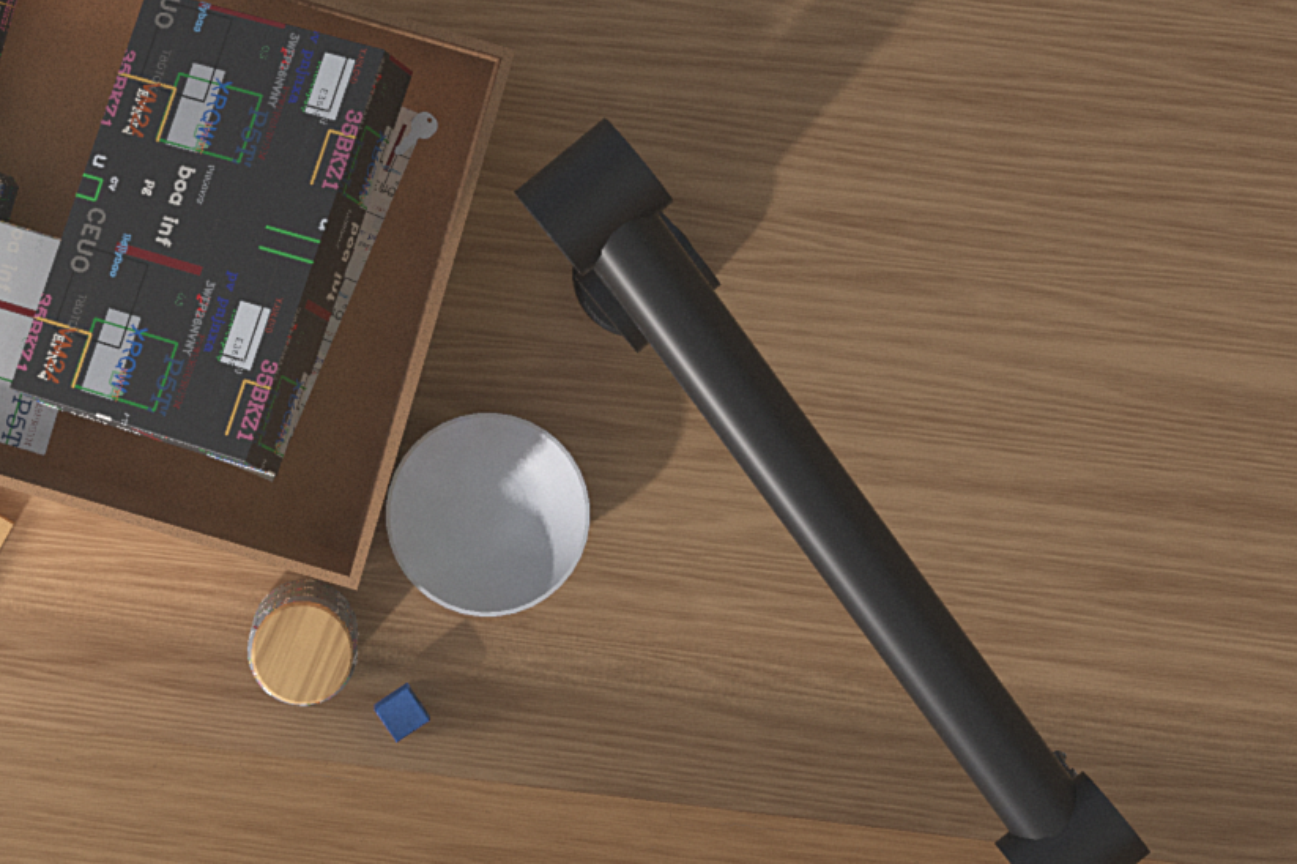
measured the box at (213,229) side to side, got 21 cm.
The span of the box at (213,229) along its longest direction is 32 cm.
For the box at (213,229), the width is 21 cm.
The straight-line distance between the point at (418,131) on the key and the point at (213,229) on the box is 29 cm.
